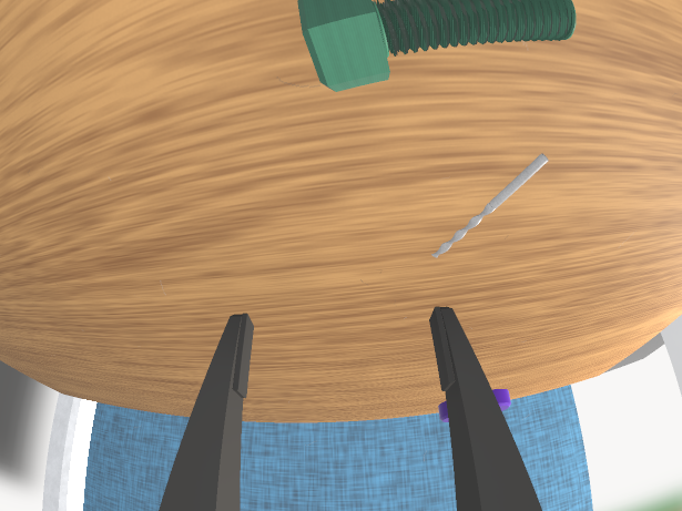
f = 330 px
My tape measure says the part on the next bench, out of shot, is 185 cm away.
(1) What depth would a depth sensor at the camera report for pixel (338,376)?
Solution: 23.4 cm
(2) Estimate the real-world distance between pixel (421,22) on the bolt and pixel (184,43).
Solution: 5 cm
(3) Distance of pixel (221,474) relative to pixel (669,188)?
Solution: 20.3 cm
